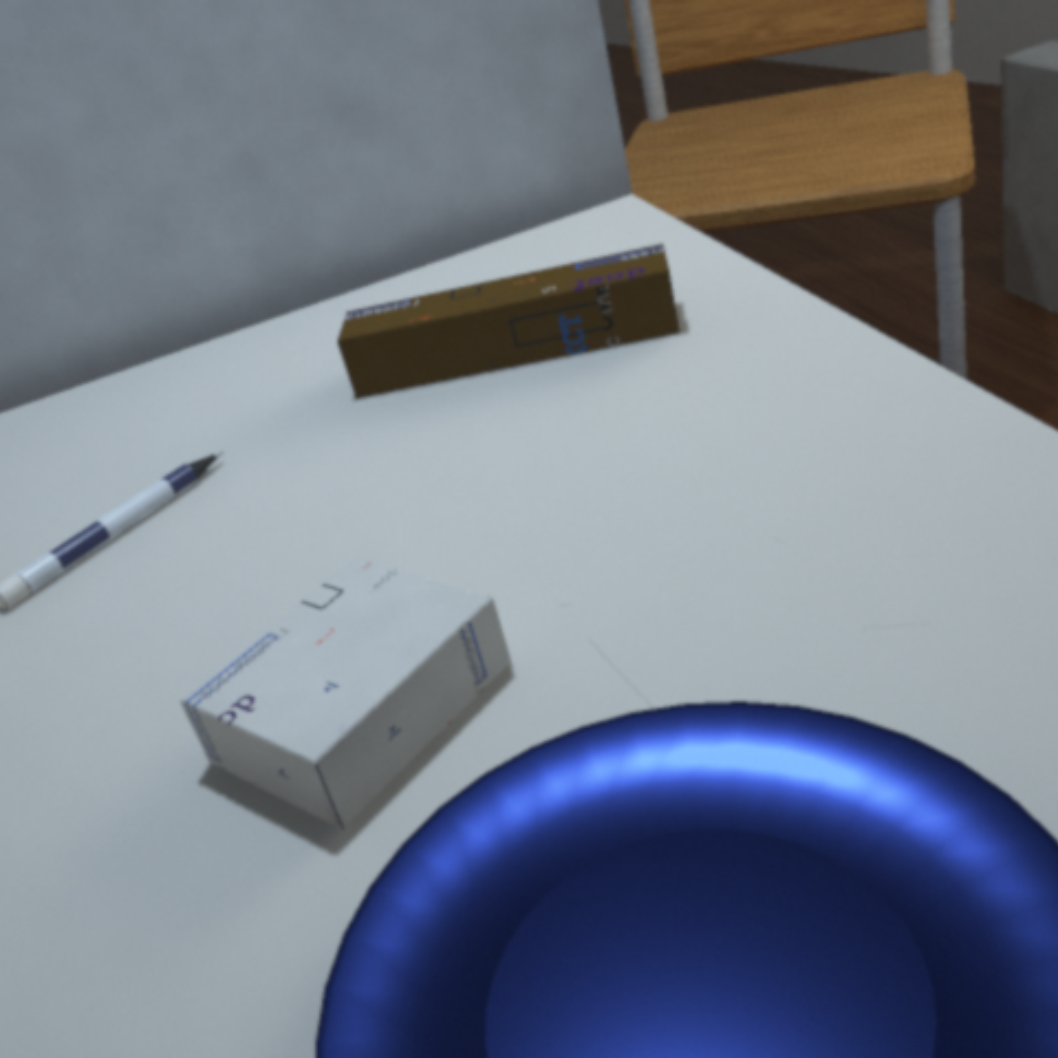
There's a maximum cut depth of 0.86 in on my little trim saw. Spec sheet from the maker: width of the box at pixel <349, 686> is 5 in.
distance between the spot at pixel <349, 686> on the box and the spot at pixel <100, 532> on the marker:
12 in
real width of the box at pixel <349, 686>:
5 in
